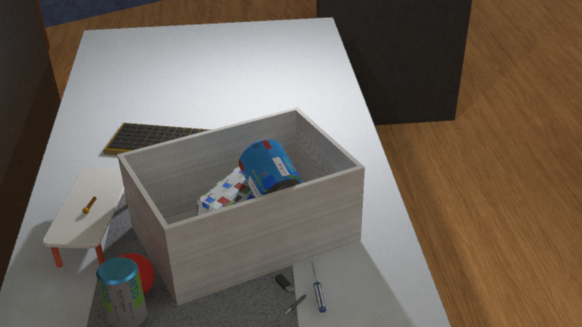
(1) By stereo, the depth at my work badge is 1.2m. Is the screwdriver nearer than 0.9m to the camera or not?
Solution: no
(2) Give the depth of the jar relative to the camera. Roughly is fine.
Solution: 1.2m
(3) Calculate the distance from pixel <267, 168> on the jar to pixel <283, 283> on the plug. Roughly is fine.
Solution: 0.2m
